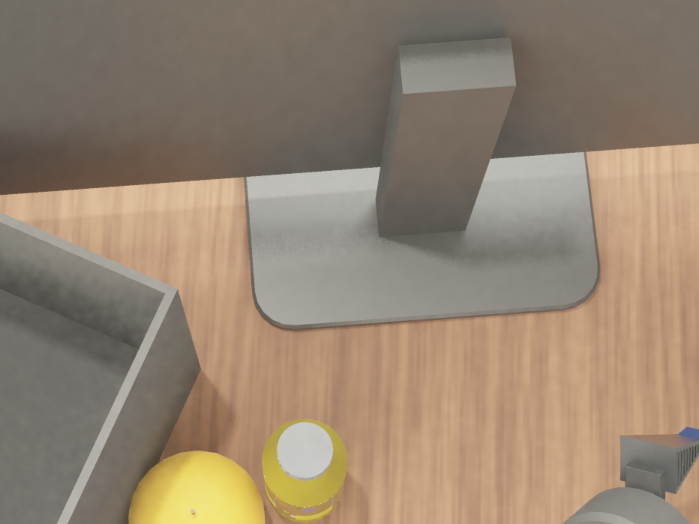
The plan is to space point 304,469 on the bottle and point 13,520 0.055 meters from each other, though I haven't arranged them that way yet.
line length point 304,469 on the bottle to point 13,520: 0.229 meters
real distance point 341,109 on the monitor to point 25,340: 0.281 meters
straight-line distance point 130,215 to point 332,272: 0.136 meters
